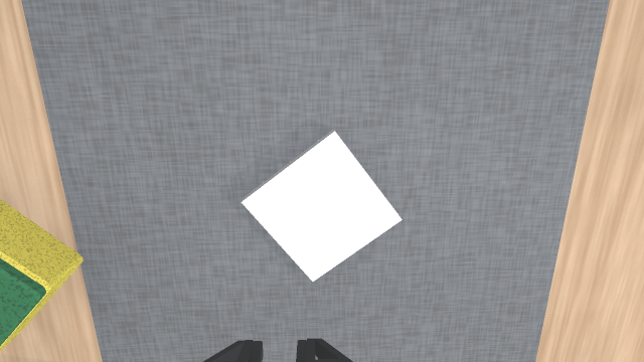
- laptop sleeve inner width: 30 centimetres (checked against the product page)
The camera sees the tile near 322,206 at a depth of 18 centimetres.
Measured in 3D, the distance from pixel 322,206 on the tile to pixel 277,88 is 6 centimetres.
